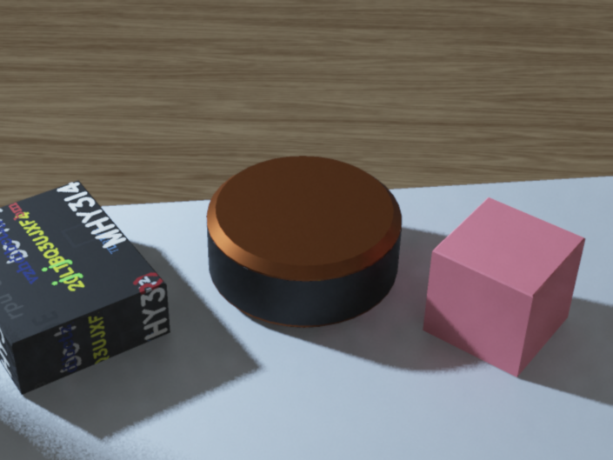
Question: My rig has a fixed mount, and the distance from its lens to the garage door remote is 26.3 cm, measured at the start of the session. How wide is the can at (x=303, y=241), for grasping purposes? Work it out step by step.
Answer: Distance from the camera ≈ 49.8 cm
Endpoints: (207, 241), (400, 241)
Span in pixels = 400 - 207 = 193 px
Focal length ≈ 1170 px
Actual span = distance from the camera * span in pixels / focal length = 49.8 * 193 / 1170 = 8.2 cm
